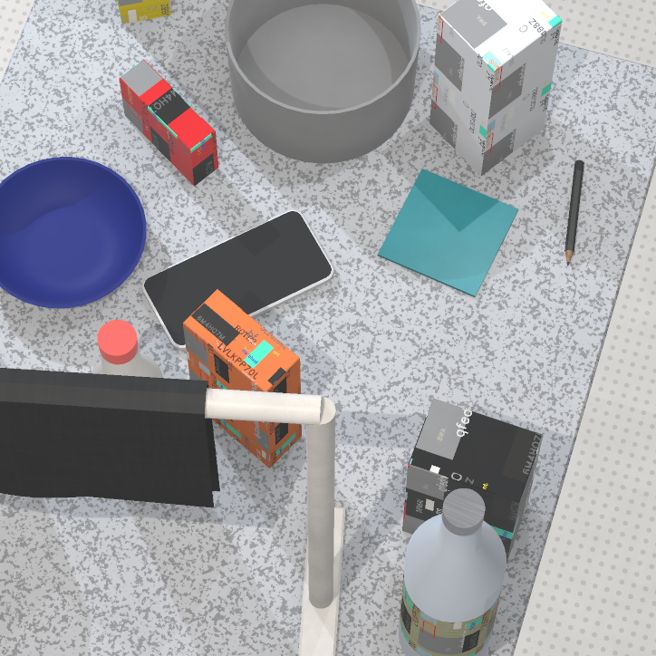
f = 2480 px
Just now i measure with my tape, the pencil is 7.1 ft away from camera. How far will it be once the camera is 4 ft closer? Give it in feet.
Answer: 3.1 ft
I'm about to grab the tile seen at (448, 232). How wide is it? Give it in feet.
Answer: approx. 0.3 ft
